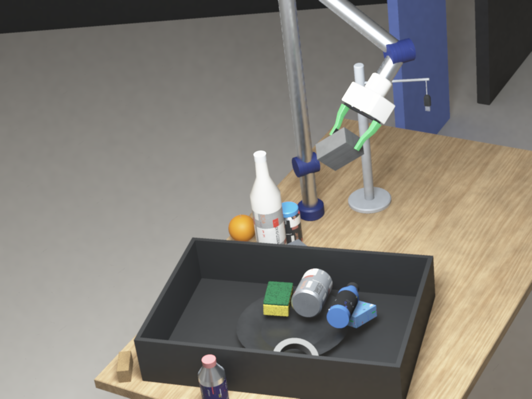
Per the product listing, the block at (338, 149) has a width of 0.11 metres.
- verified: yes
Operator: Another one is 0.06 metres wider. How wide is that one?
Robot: It works out to 0.17 metres.
